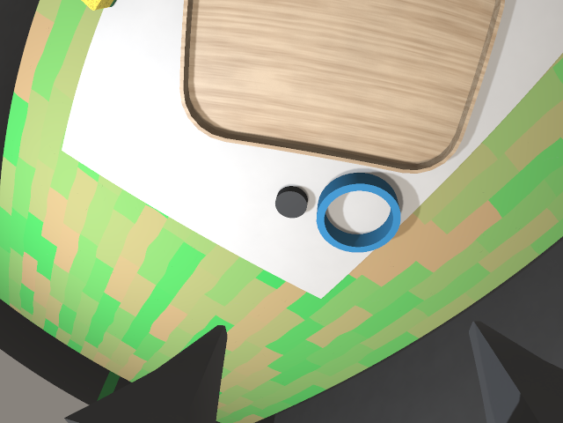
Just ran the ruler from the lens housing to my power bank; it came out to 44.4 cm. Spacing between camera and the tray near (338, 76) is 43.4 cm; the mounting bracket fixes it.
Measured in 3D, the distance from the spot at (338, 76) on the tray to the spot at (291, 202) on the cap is 19.7 cm.
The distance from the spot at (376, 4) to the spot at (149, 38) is 30 cm.
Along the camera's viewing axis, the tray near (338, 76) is 43.4 cm out.
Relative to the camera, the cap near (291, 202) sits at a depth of 54 cm.
